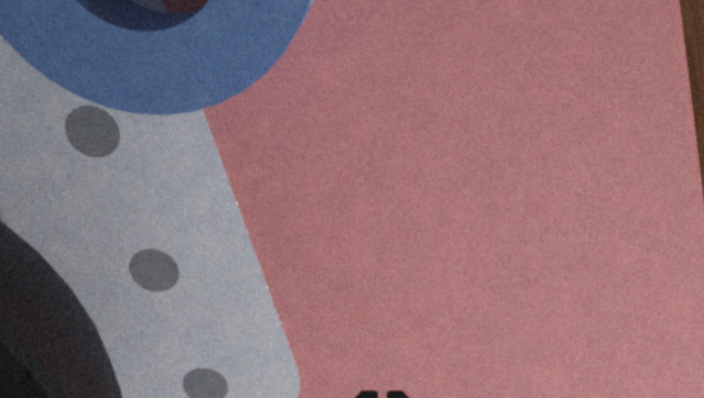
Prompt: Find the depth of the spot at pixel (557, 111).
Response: 5.9 inches.

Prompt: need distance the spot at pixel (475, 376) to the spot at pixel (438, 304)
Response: 1 inch.

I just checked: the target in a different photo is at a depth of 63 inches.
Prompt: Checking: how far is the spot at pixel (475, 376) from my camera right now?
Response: 7.2 inches.

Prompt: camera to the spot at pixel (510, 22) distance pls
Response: 5.7 inches.

